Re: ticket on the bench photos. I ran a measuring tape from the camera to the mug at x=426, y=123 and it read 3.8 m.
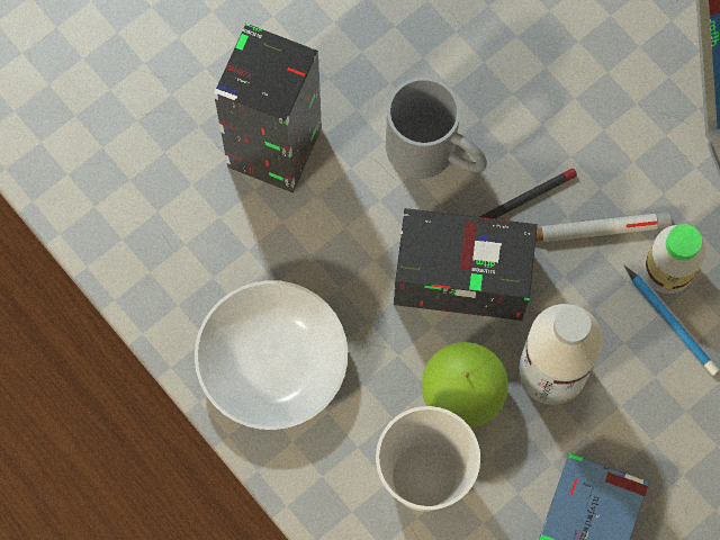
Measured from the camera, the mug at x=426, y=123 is 3.8 m away.
